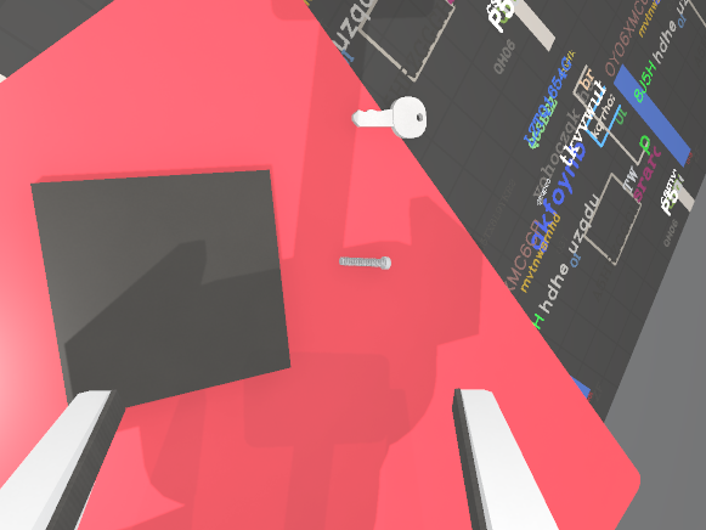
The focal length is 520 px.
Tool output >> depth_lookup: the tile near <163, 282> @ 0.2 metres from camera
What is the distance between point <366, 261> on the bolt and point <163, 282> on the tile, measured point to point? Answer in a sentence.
I get 0.09 metres.
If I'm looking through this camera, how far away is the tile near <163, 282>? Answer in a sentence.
The camera is 0.2 metres from the tile near <163, 282>.
